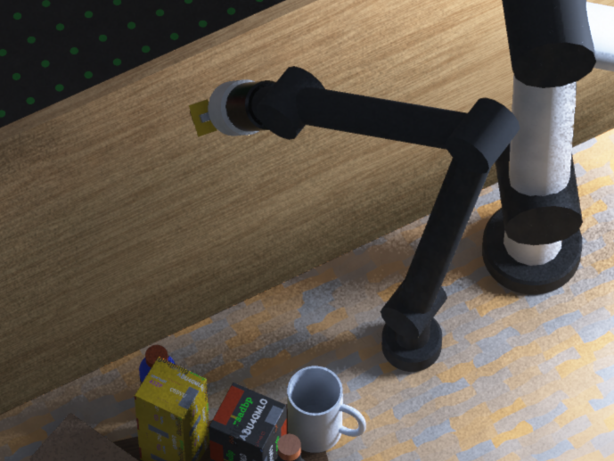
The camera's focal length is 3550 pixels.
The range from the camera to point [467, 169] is 14 feet.
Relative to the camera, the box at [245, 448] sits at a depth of 15 feet.
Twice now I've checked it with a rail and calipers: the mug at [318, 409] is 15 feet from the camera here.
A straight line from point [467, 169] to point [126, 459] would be 2 feet long.
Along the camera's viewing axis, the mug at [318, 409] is 15 feet out.
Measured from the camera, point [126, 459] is 15 feet away.
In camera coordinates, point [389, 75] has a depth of 16 feet.
